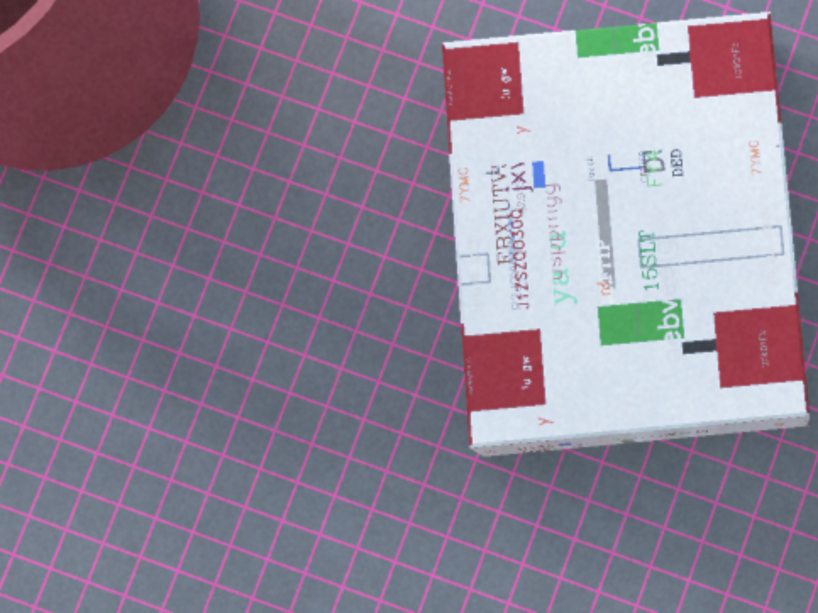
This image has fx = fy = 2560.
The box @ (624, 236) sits 0.575 meters from the camera.
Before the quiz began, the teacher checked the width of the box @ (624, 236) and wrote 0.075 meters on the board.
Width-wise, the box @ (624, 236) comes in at 0.075 meters.
